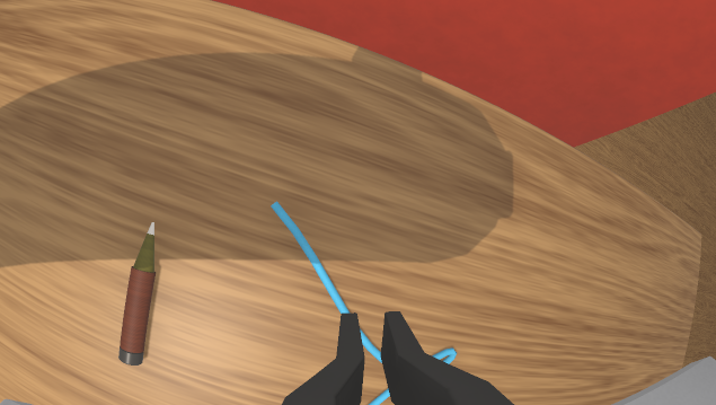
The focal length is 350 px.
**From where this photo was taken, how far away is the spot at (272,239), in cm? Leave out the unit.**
24

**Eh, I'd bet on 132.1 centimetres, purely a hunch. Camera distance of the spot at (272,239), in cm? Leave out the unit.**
24

